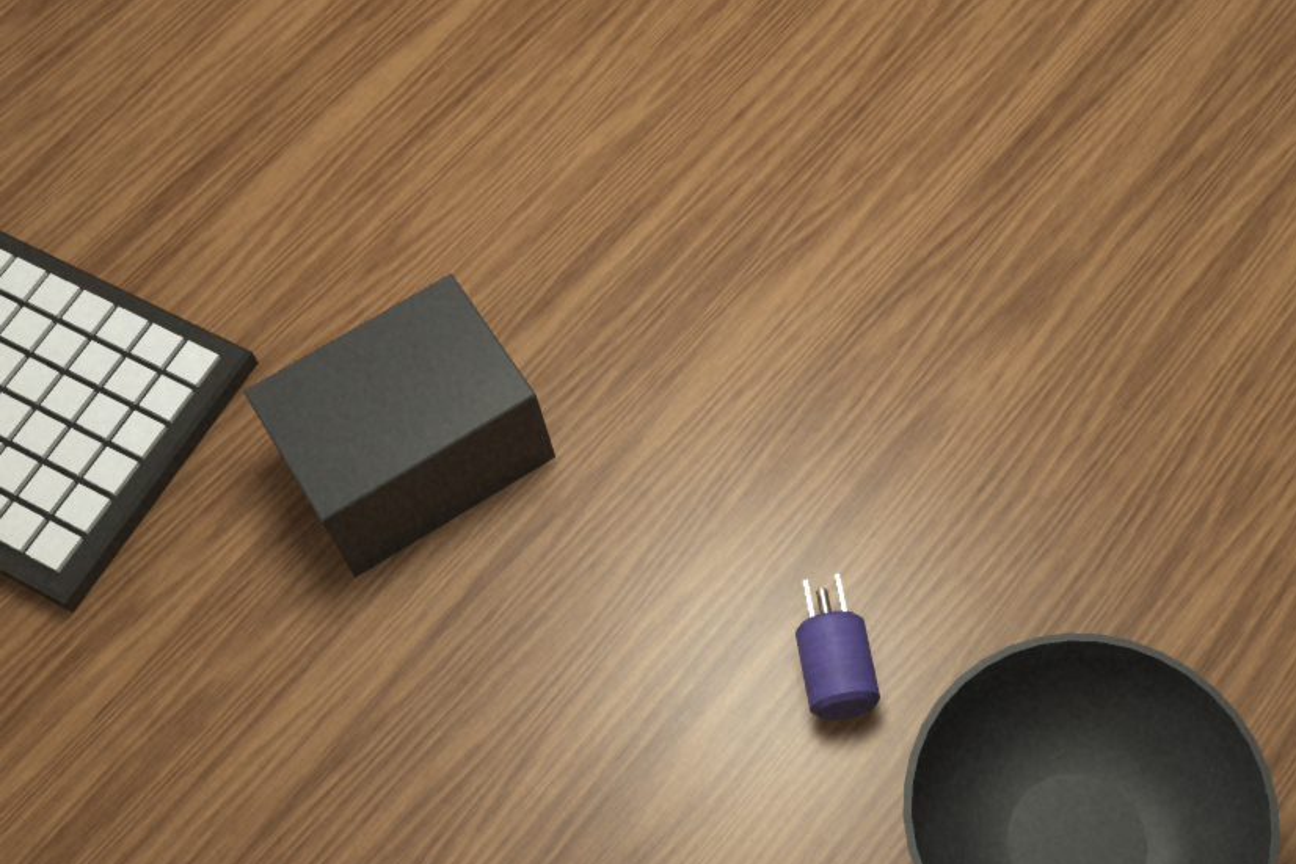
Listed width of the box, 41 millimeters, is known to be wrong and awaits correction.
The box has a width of 95 millimeters.
